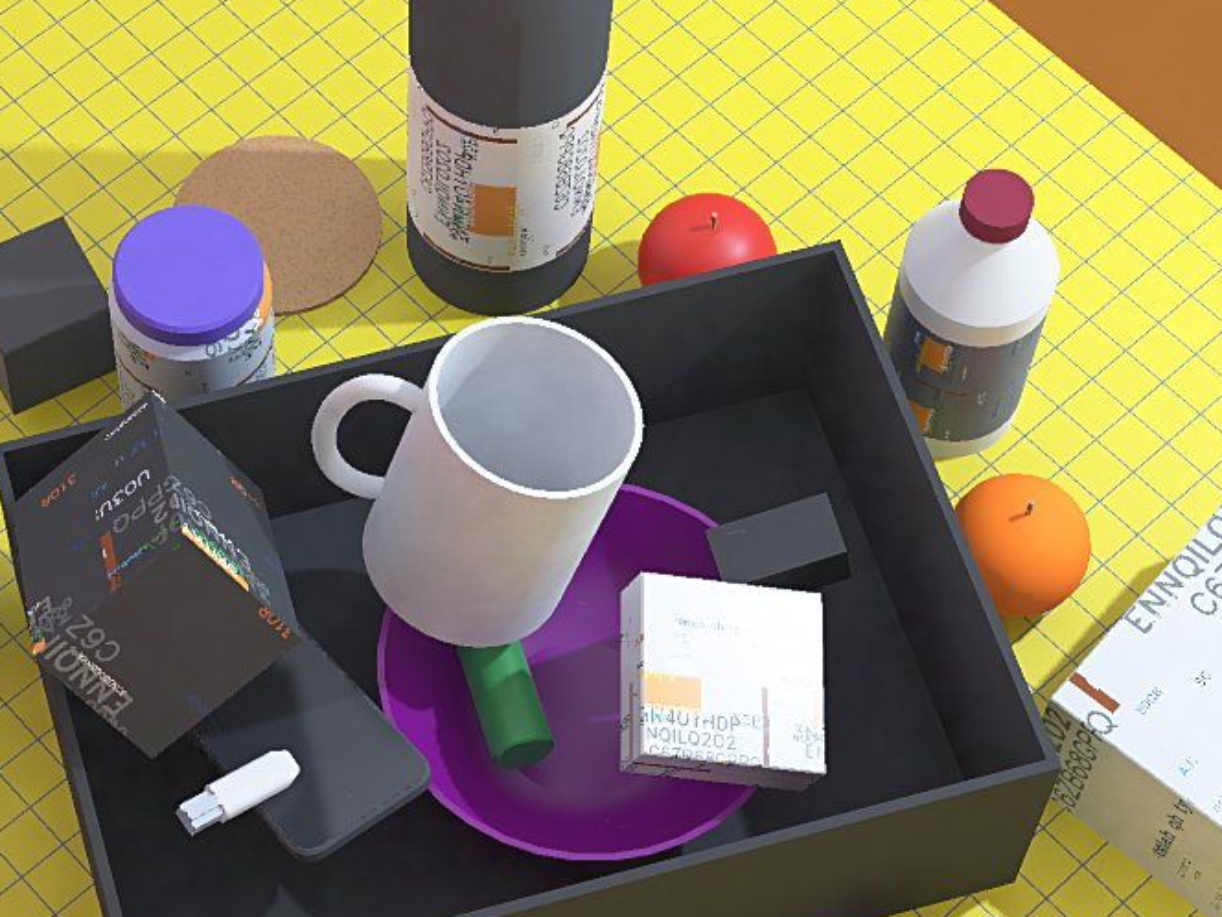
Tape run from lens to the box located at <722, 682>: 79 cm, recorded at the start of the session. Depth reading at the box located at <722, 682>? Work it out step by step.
Depth ≈ 79.0 cm (from the question)
There's nothing to calculate: the depth is 79.0 cm.
